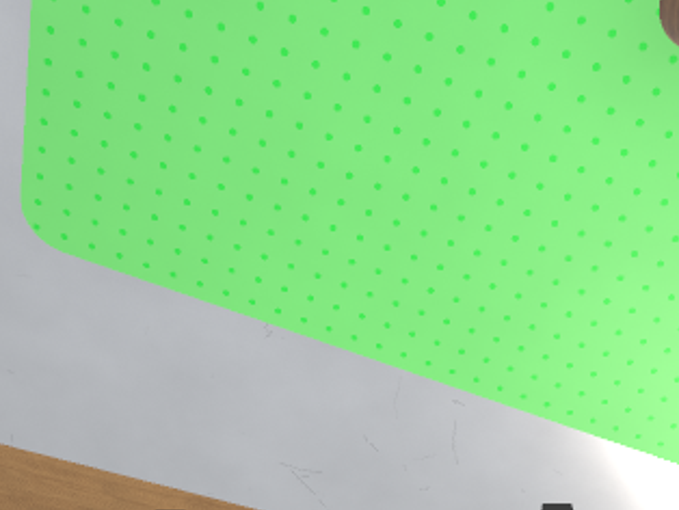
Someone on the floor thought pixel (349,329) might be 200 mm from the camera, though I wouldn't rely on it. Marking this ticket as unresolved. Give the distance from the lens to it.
approximately 277 mm
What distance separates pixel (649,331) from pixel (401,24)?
approximately 148 mm
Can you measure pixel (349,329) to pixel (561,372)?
approximately 90 mm
